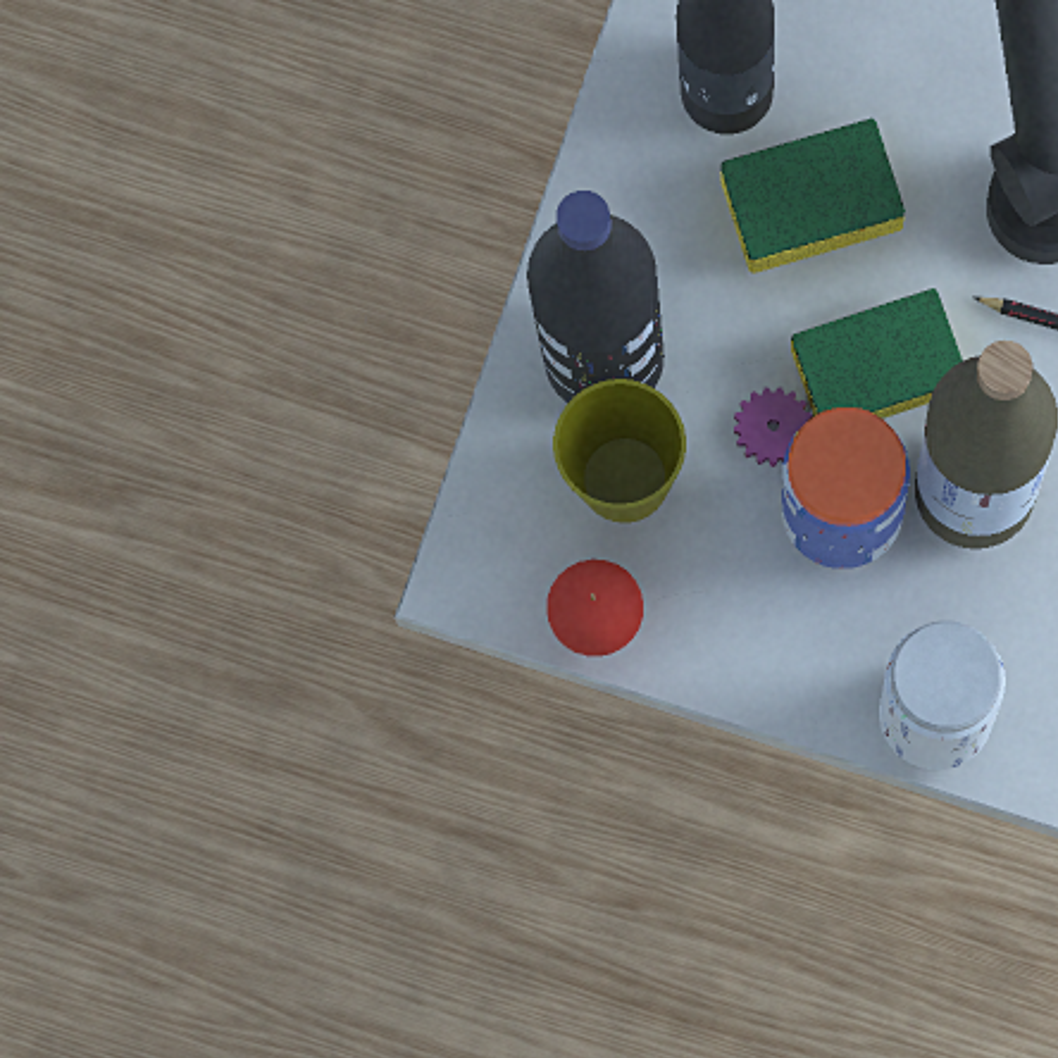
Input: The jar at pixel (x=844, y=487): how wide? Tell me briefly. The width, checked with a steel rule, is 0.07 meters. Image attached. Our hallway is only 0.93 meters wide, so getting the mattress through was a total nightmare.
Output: 0.07 meters wide.
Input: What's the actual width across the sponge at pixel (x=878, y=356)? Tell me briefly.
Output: 0.06 meters
